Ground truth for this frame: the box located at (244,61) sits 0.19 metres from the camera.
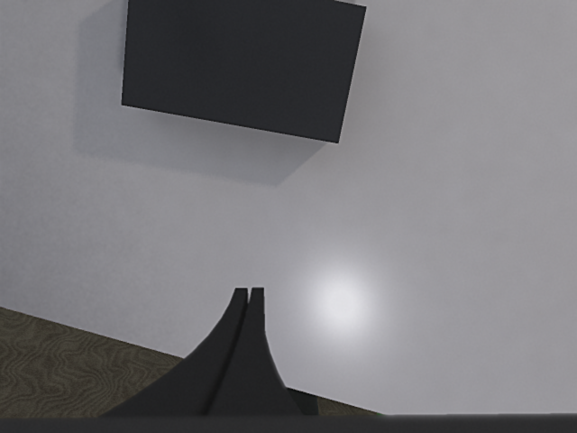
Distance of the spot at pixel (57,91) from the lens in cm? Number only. 21.6
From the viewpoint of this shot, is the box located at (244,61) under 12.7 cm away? Nope.
